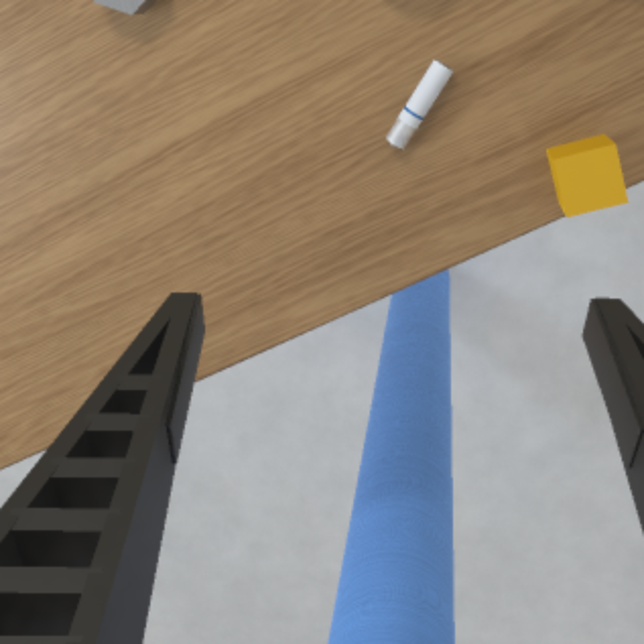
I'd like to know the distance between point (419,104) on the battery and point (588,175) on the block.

about 8.4 centimetres

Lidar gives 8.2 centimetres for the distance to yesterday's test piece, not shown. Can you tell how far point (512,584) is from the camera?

about 153.8 centimetres

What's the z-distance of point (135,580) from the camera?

about 11 centimetres

